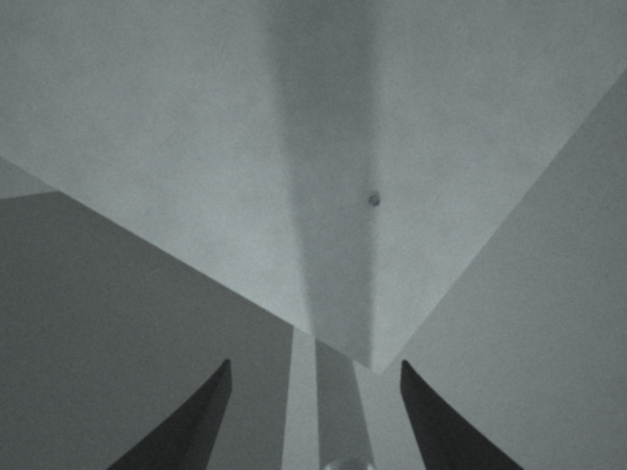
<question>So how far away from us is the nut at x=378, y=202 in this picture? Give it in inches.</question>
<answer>16.2</answer>
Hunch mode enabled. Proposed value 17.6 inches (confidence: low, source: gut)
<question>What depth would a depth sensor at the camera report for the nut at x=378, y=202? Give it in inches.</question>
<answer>16.2</answer>
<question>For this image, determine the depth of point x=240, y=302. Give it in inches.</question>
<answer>41.9</answer>
